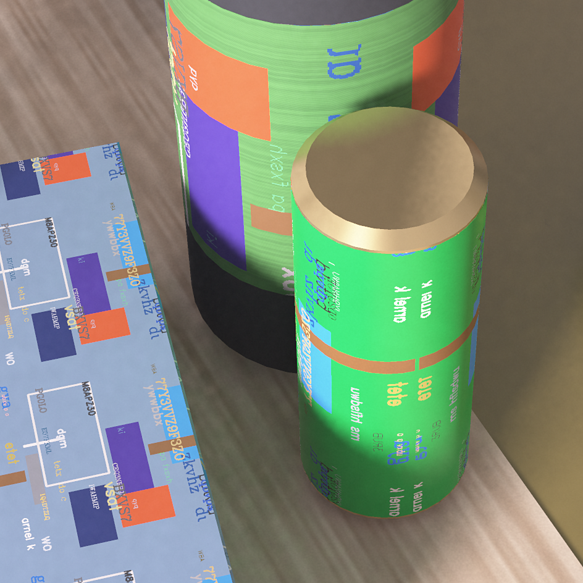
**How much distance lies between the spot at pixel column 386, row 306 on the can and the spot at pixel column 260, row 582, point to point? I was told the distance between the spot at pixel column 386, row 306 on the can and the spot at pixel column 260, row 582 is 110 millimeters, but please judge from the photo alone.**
115 millimeters

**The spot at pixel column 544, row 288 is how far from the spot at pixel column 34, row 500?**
216 millimeters

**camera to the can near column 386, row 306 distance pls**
549 millimeters

